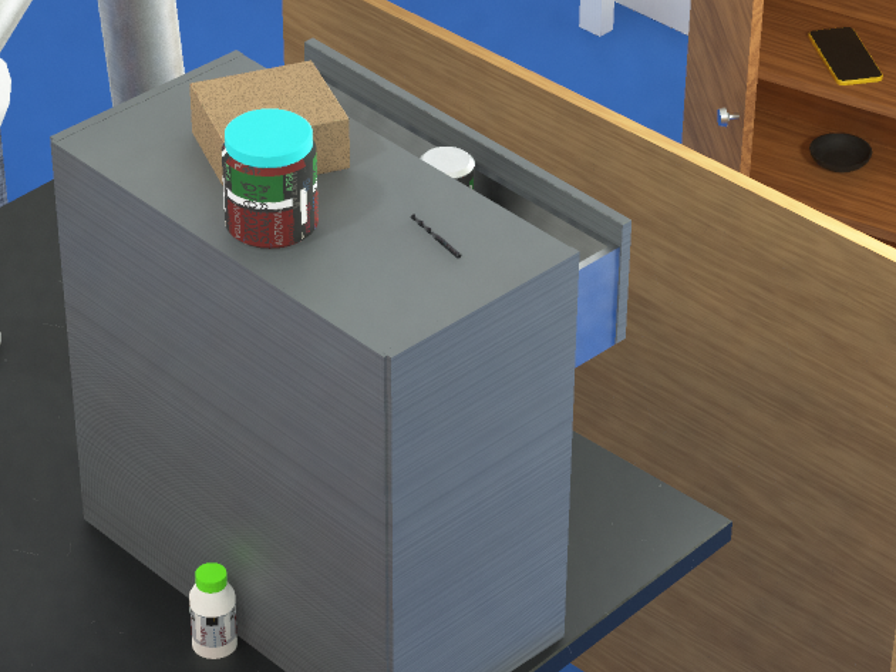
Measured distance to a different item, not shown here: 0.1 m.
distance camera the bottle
2.9 m
